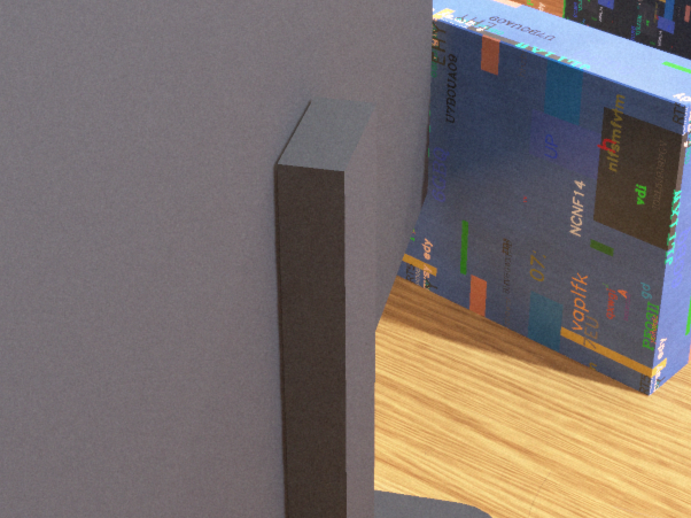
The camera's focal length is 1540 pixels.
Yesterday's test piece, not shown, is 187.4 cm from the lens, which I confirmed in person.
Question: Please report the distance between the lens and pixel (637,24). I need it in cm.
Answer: 99.2 cm

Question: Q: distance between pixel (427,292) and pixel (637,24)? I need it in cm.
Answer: 22 cm

